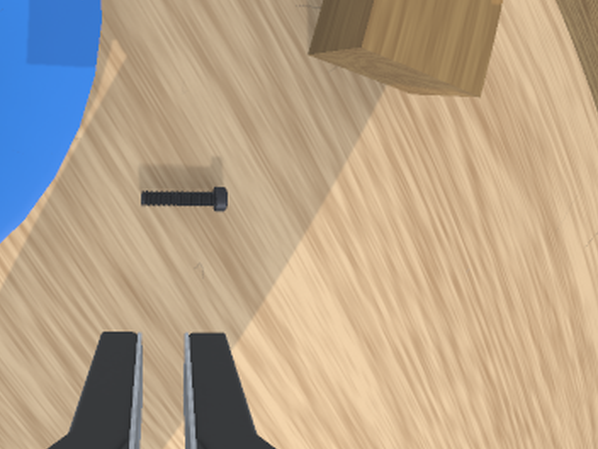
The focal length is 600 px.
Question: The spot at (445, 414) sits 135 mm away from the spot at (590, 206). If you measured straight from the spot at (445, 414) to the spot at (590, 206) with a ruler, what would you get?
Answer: 135 mm.

